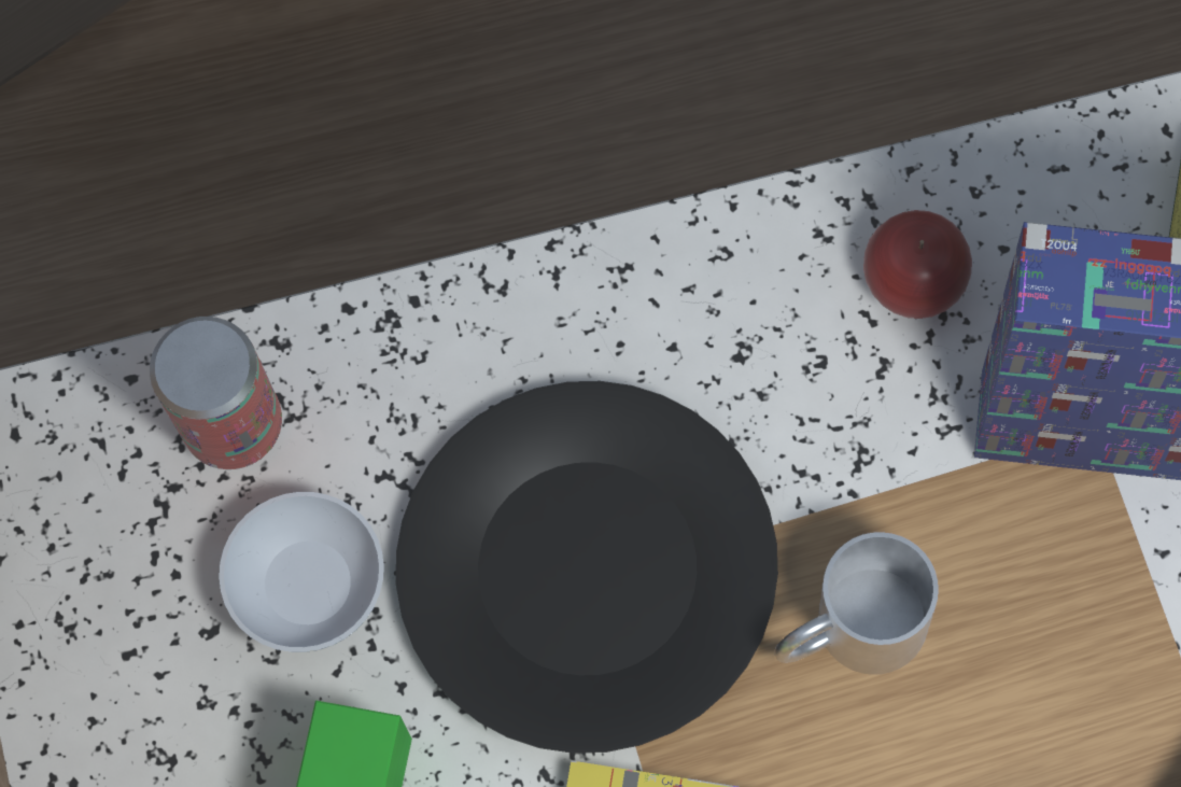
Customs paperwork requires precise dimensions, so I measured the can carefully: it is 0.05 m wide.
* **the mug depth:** 1.5 m.
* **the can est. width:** 0.05 m.
